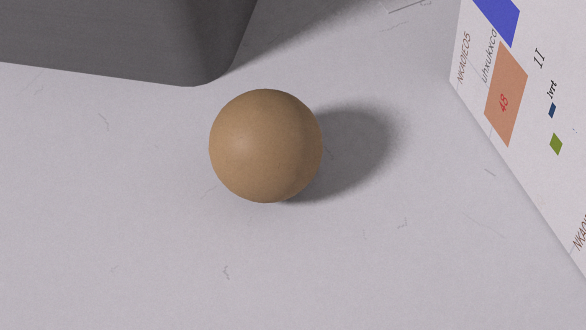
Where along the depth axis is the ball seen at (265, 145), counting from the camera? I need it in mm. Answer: The range from the camera to the ball seen at (265, 145) is 241 mm.
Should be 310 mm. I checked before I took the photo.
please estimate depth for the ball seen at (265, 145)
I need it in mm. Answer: The camera sees the ball seen at (265, 145) at a depth of 310 mm.
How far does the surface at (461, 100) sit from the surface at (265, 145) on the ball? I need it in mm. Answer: From the surface at (265, 145) on the ball to the surface at (461, 100) it is 128 mm.
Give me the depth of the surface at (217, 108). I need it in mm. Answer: The range from the camera to the surface at (217, 108) is 391 mm.
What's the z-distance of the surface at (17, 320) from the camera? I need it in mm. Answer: The depth of the surface at (17, 320) is 324 mm.
